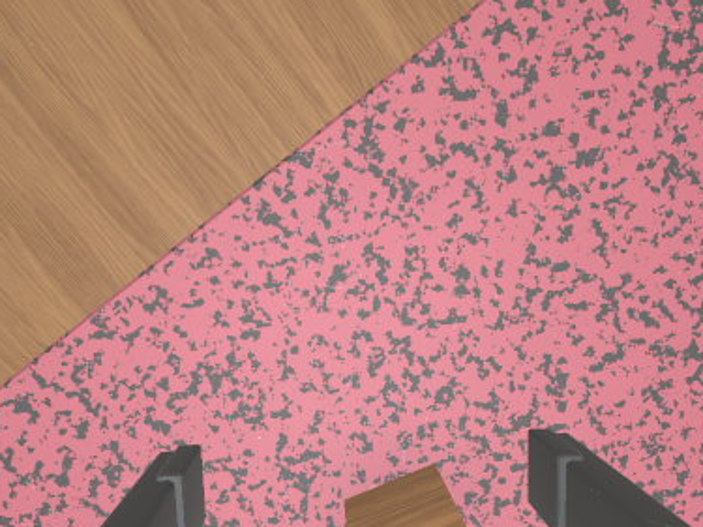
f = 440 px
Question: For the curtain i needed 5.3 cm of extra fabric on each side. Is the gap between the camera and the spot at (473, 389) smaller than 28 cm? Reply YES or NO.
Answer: YES.

